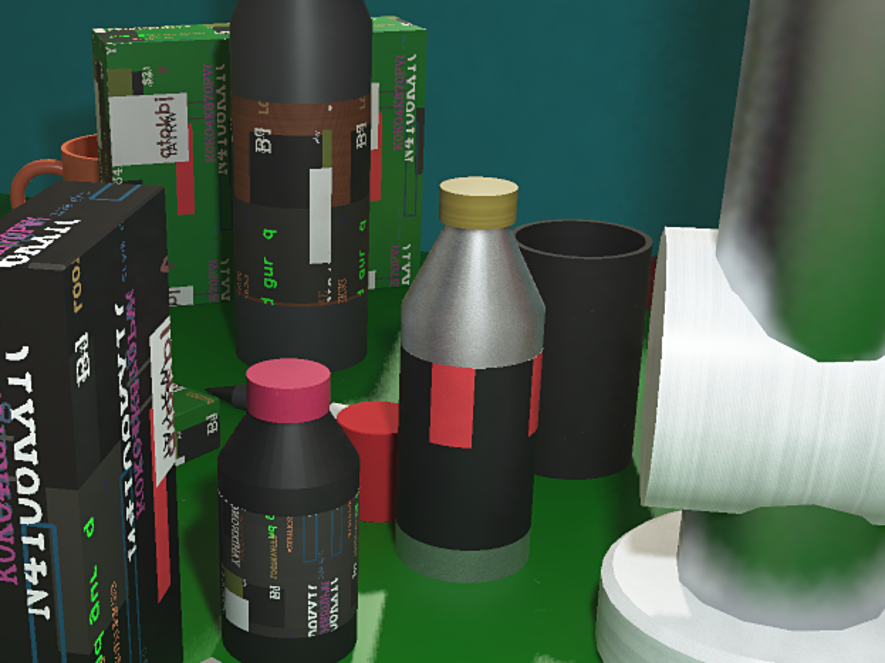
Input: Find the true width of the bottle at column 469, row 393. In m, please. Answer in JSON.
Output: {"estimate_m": 0.056}
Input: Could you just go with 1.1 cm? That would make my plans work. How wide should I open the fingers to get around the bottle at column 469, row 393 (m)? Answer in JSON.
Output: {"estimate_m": 0.056}
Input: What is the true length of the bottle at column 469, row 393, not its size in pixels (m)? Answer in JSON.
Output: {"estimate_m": 0.163}
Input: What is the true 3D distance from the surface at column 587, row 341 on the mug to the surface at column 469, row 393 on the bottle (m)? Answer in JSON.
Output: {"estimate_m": 0.119}
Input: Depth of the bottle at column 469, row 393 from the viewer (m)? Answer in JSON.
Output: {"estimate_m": 0.58}
